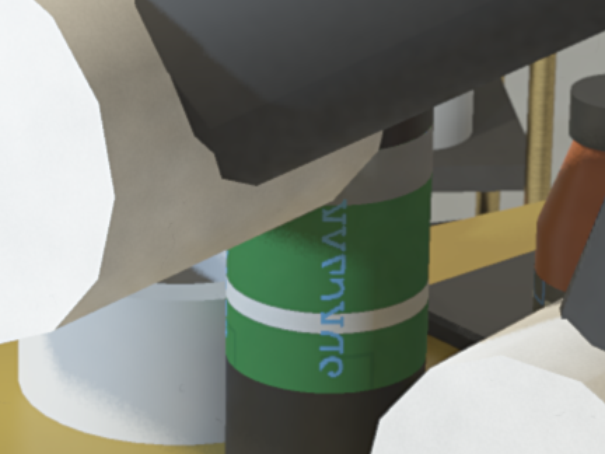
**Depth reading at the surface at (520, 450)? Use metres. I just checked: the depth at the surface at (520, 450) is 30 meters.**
I think there's been a mix-up: it looks like 0.918 meters, not 30 meters.

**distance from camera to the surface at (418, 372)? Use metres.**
1.149 meters.

